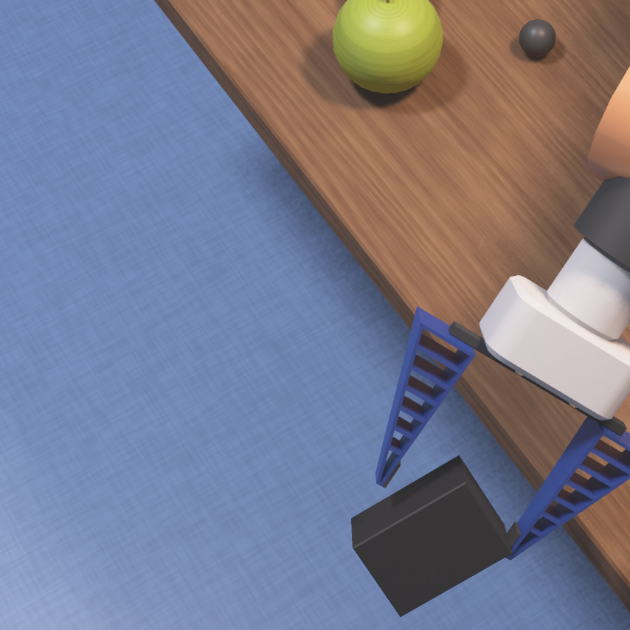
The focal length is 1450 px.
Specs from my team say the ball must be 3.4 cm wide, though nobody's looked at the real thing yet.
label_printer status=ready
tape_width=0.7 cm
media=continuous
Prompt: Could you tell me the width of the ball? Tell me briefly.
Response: roughly 2.7 cm

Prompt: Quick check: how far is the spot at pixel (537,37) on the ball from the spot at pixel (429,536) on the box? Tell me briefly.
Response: I get 44.6 cm.

